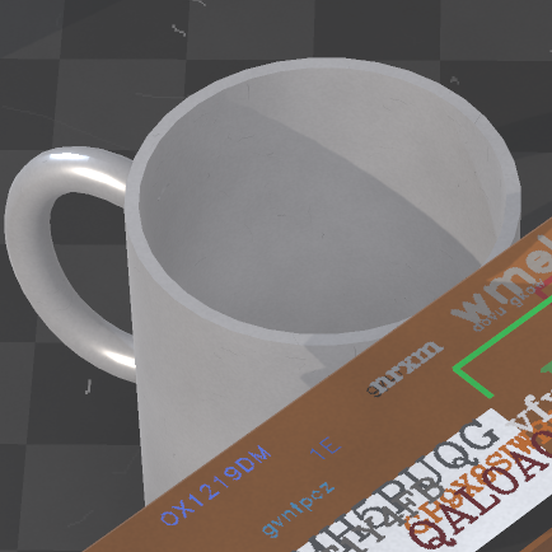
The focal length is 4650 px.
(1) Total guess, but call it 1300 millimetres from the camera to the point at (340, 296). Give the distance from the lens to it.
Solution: 1036 millimetres.
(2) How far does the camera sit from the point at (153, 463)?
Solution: 994 millimetres.
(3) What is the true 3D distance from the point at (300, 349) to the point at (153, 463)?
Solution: 75 millimetres.
